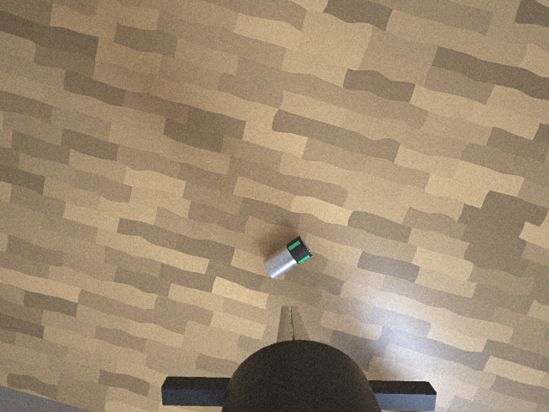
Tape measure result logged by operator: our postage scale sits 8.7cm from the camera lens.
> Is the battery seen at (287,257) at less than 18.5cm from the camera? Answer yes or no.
No
